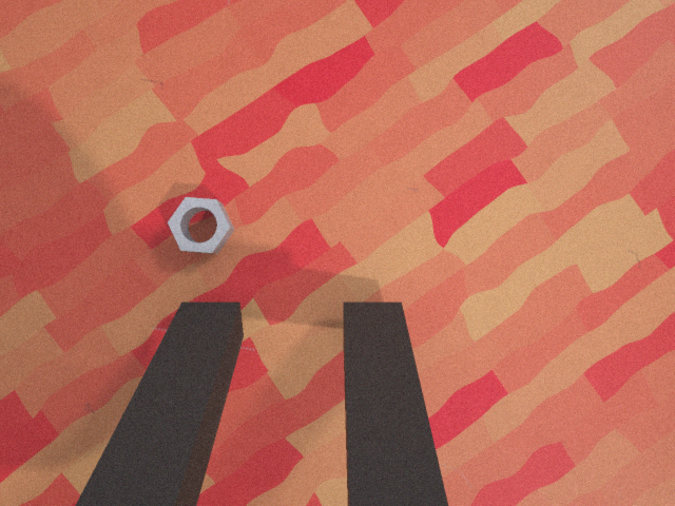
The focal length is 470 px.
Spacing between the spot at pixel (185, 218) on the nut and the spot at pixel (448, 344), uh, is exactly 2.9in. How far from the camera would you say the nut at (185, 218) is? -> ~4.6in
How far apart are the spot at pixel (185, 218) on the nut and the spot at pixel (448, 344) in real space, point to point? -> 2.9in
